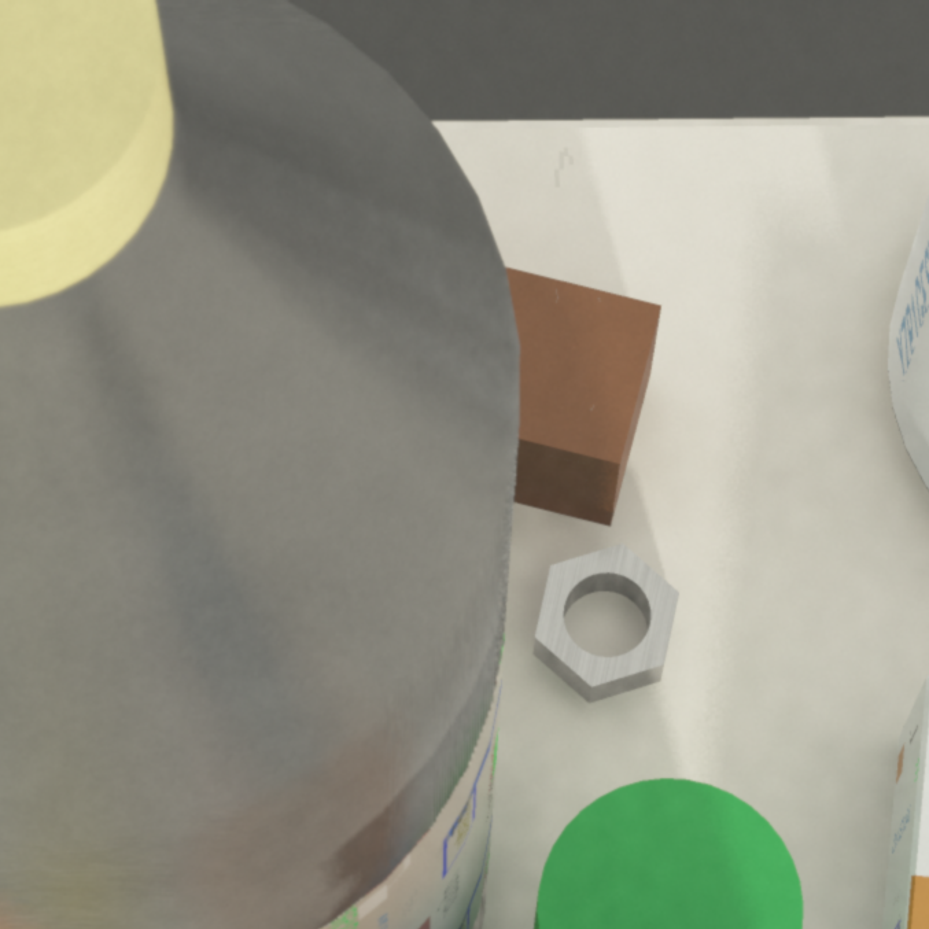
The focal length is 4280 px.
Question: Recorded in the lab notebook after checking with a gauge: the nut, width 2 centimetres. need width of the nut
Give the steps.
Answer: Physical size ≈ 2.0 cm (as stated)
No estimate is needed, so the answer is 2.0 cm.
